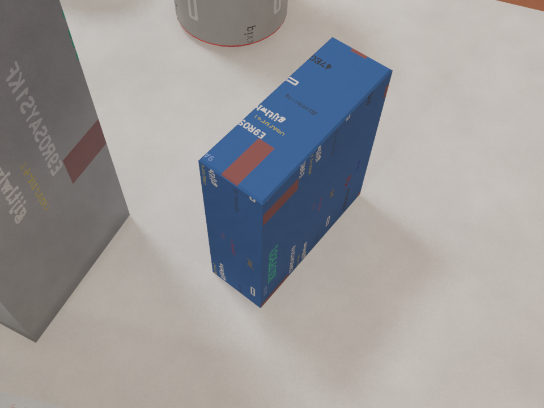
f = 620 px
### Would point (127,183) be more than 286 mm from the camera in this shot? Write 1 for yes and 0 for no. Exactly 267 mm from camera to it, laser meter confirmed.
0

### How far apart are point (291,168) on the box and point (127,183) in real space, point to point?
about 110 mm

